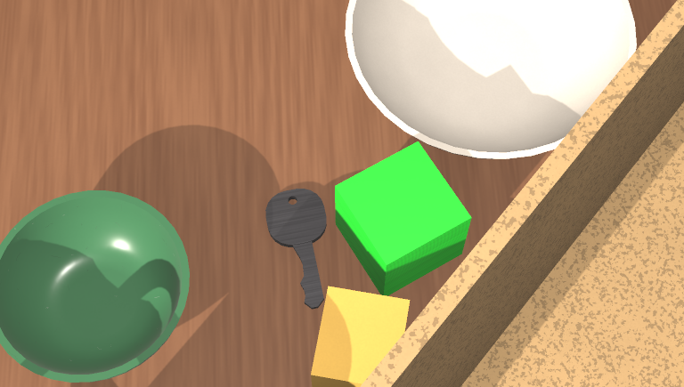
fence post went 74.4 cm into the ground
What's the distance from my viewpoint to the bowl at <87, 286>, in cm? 46 cm
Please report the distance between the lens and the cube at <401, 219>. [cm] 43.4 cm
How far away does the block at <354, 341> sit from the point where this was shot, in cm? 41.4 cm
